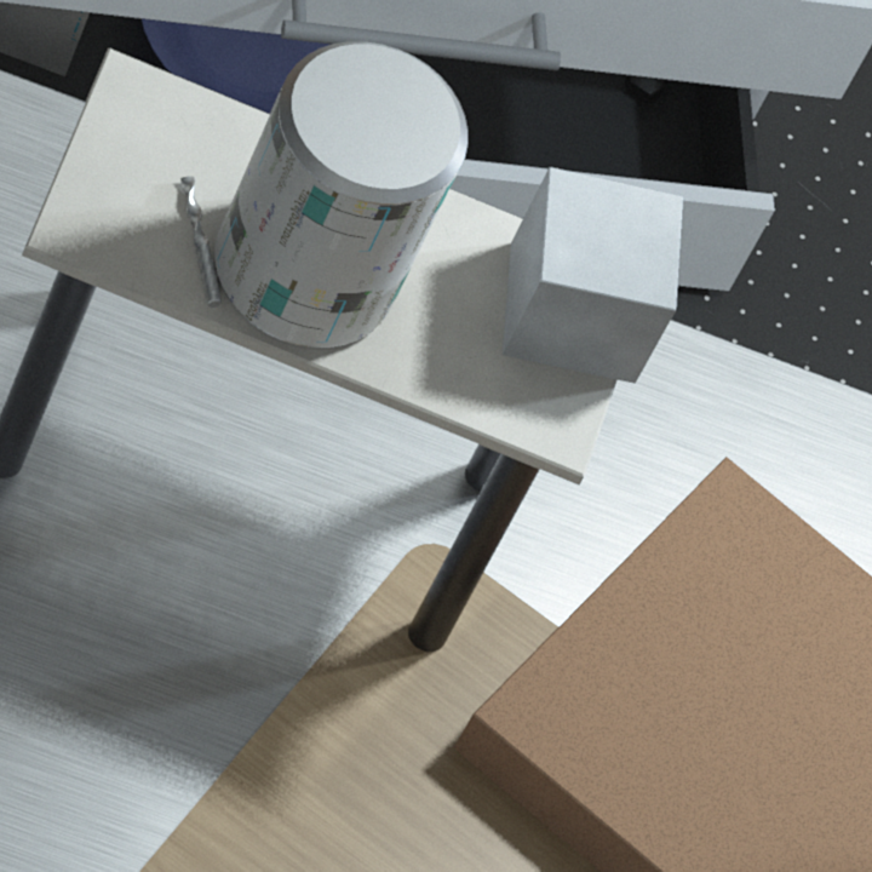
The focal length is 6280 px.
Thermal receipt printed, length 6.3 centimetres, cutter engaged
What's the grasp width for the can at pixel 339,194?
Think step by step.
Depth ≈ 238.8 cm
Edges: (254, 154), (425, 235)
Apparent size = √((425 − 254)² + (235 − 154)²) = 189 px
Physical size = depth × apparent size / focal length = 238.8 × 189 / 6280 = 7.2 cm
